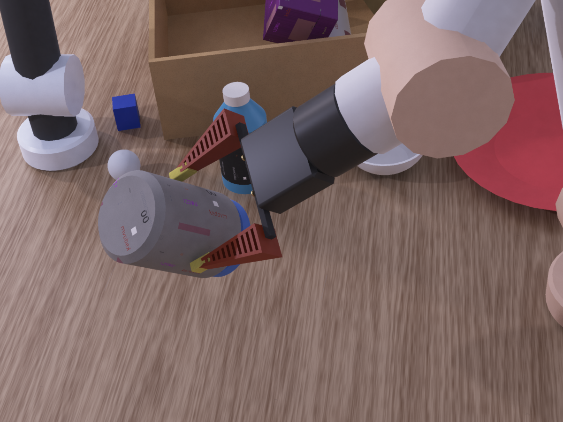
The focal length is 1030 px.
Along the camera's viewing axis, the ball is 1.24 m out.
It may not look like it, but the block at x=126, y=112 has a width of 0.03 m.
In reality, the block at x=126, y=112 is 0.03 m wide.
